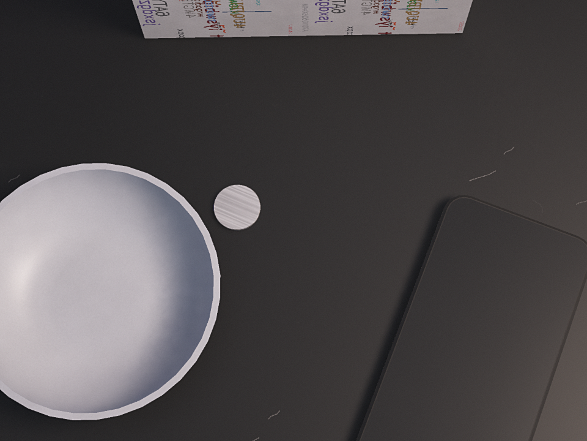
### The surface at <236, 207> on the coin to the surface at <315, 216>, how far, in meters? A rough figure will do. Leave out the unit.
0.04

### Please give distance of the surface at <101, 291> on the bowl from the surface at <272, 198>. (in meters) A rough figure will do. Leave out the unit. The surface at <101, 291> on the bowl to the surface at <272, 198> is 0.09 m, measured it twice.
0.09

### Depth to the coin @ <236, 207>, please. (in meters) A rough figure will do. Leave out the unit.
0.52

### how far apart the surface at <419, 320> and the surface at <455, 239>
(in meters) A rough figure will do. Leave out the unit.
0.04

